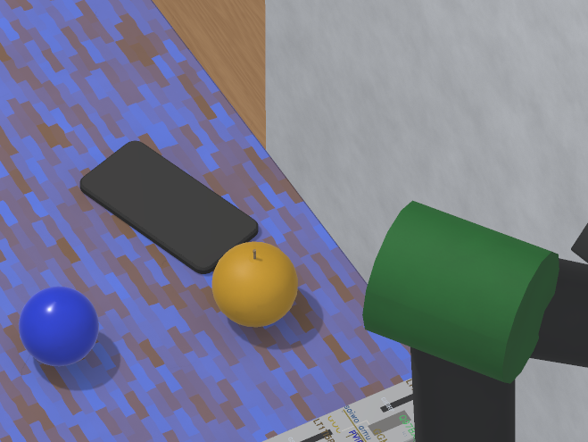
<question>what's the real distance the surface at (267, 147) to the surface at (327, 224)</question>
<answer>around 0.14 m</answer>
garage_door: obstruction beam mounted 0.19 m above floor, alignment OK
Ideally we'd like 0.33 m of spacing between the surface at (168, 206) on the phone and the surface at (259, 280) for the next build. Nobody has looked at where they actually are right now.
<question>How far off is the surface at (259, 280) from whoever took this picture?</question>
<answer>around 2.76 m</answer>
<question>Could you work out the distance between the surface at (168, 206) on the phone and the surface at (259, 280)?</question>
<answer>around 0.16 m</answer>
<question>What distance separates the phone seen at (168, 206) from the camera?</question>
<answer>around 2.88 m</answer>
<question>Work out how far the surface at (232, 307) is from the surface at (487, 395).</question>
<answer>around 0.76 m</answer>
